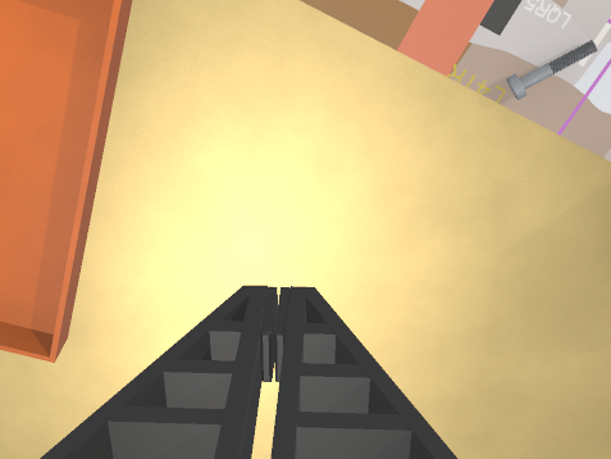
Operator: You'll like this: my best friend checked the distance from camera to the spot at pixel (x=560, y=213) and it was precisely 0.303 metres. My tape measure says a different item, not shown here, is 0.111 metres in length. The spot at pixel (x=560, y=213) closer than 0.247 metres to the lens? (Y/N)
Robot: N
